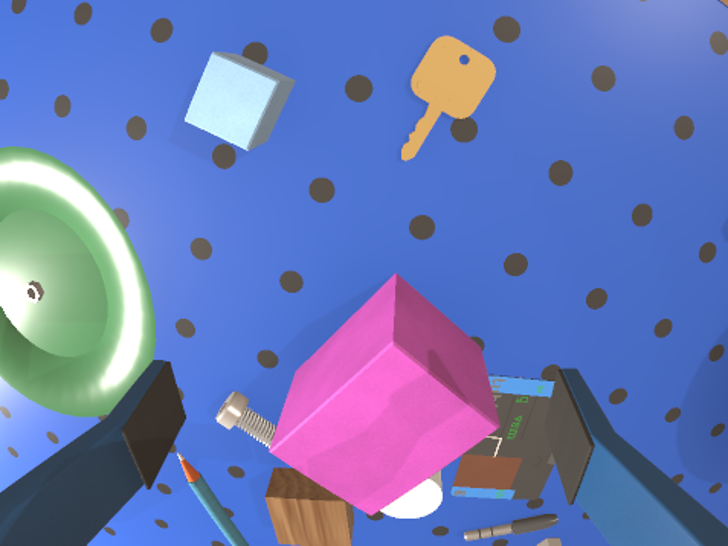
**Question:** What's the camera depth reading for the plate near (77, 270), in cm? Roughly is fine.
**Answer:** 21 cm.

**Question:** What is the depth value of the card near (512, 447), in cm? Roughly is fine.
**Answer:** 24 cm.

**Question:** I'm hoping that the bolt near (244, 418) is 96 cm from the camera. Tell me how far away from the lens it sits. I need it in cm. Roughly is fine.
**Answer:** 23 cm.

